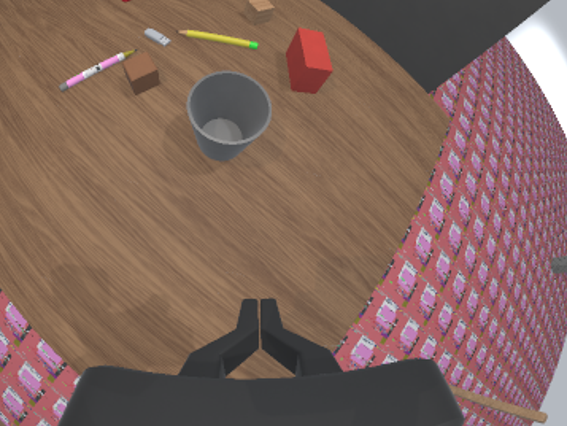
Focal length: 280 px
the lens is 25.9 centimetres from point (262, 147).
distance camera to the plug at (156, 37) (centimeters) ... 23.2
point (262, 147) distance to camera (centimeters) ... 25.9
